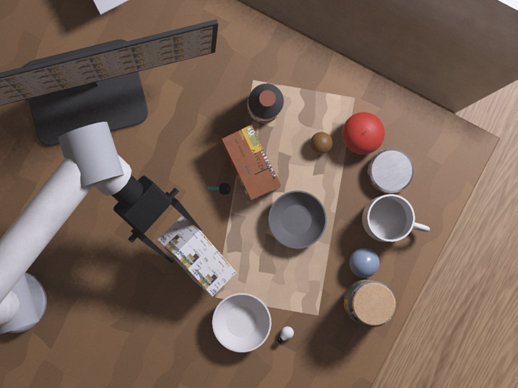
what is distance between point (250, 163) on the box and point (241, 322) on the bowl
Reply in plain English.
It's about 1 ft.
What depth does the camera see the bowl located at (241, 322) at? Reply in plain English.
That's 8.6 ft.
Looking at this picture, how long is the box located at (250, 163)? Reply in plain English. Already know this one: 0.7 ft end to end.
I'll go with the given 0.7 ft.
